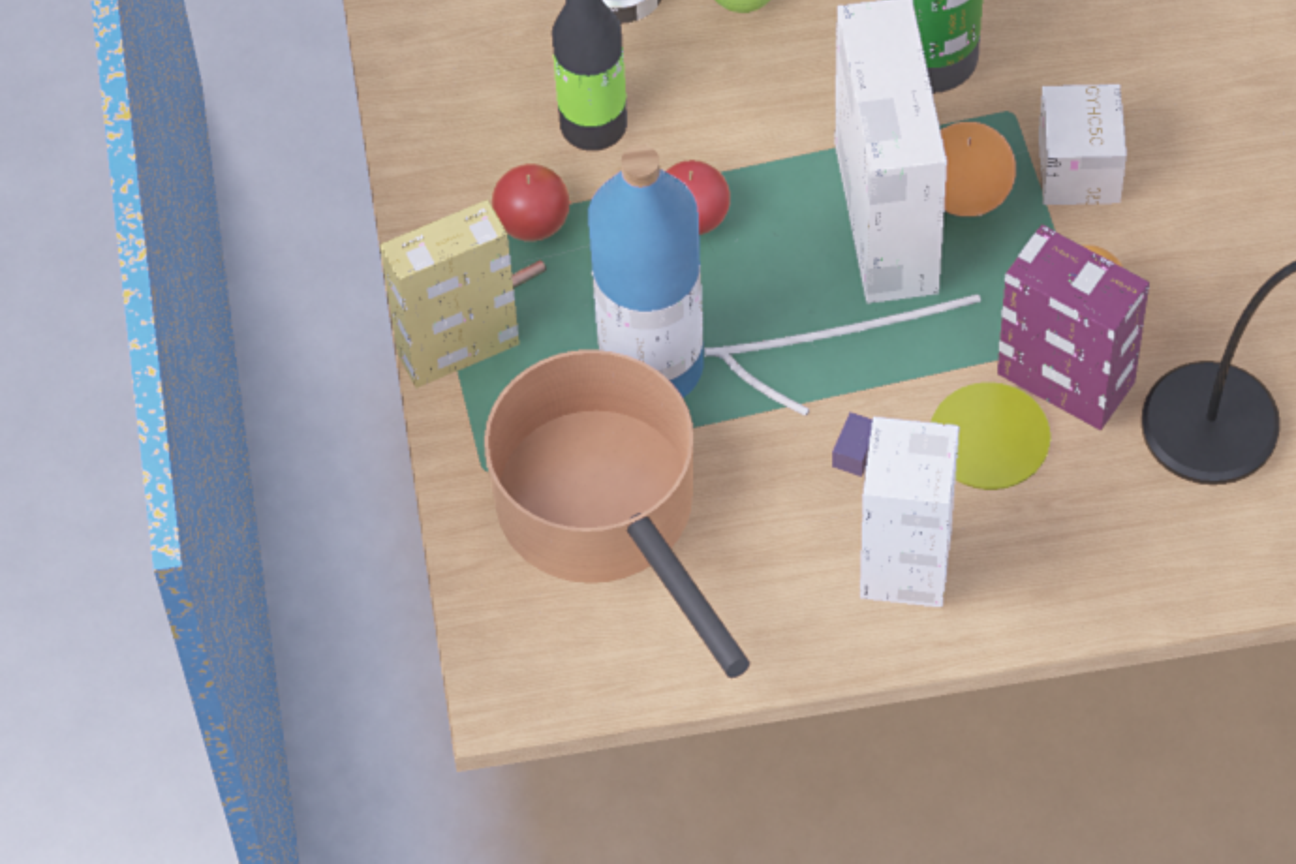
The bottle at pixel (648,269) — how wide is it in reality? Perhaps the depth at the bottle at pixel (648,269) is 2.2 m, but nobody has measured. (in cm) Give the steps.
Distance ≈ 328.1 cm
Edges: (595, 274), (700, 269)
Apparent span = √((700 - 595)² + (274 - 269)²) = 105 px
Focal length ≈ 4070 px
Real span = distance × apparent span / focal length = 328.1 × 105 / 4070 = 8.5 cm
